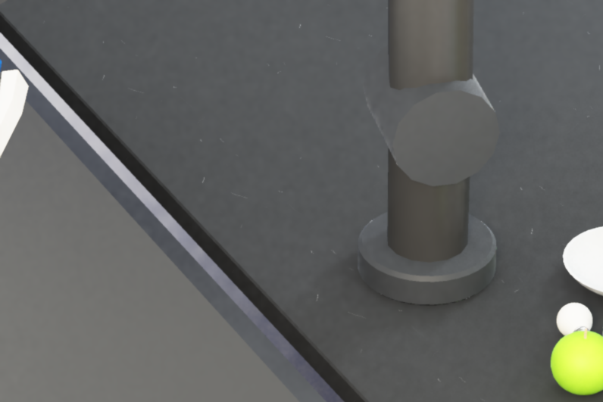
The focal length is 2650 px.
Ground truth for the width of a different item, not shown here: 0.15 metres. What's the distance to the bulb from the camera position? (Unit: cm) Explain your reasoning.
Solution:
True span ≈ 3.4 cm
Edges: (557, 321), (591, 314)
Span in the image = sqrt((591 - 557)^2 + (321 - 314)^2) = 35 px
Depth = focal length * true span / span in the image = 2650 * 3.4 / 35 = 257.4 cm
